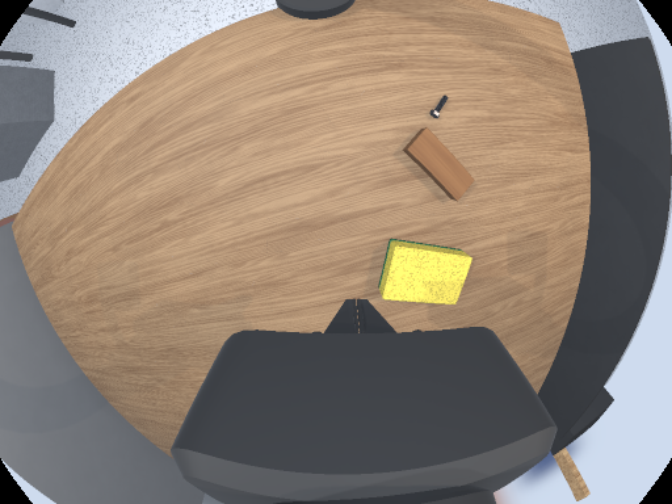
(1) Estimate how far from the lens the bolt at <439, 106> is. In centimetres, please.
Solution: ~20.2cm
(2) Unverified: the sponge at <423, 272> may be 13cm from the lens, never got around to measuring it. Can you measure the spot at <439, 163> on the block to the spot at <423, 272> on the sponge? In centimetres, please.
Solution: ~11.2cm
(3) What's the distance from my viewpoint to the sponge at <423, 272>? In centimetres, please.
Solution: ~24.3cm
